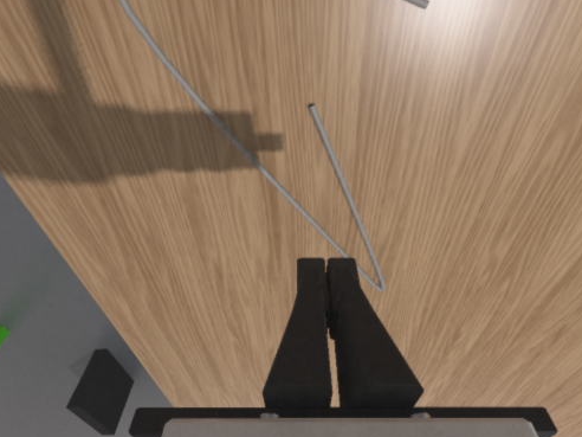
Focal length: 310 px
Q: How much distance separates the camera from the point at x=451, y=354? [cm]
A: 37.7 cm
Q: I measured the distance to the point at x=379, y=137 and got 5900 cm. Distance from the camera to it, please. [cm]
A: Roughly 19.6 cm. The 5900 cm figure must have the wrong number or unit.
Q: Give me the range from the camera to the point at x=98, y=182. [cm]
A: 21.9 cm
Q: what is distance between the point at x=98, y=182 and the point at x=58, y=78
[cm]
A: 6.9 cm
